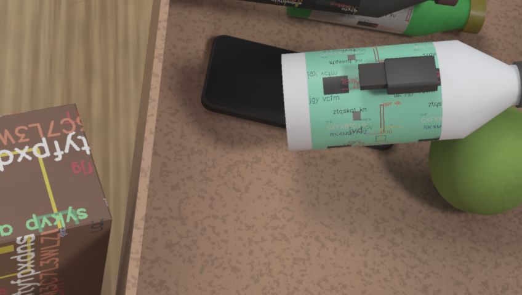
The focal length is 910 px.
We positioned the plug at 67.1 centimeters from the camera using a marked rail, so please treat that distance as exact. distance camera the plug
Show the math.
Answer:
Depth = 67.1 cm (given)
So the depth is 67.1 cm.
